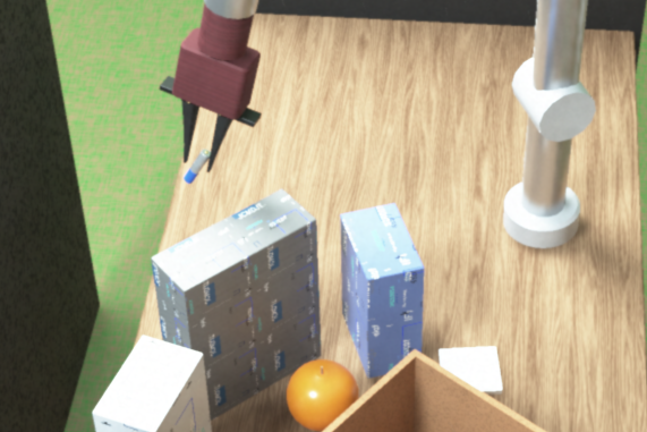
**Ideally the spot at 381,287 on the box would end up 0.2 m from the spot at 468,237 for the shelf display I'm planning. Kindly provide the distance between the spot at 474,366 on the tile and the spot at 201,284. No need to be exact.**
approximately 0.3 m

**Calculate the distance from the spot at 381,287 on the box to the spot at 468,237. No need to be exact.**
approximately 0.3 m

